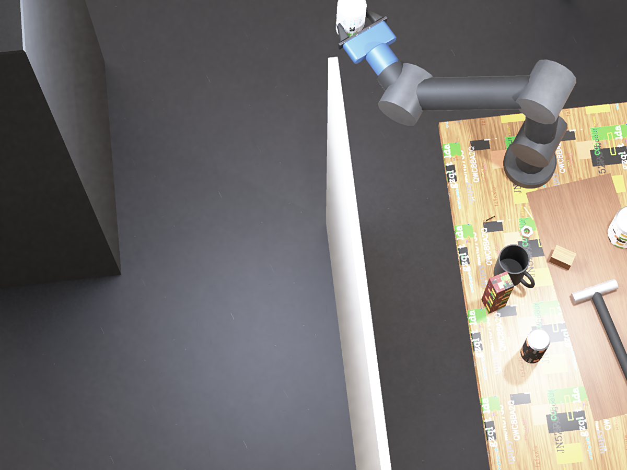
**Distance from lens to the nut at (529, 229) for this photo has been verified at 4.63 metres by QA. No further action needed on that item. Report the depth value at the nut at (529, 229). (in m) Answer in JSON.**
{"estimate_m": 4.63}

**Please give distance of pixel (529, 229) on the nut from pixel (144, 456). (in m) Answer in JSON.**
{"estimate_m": 1.64}

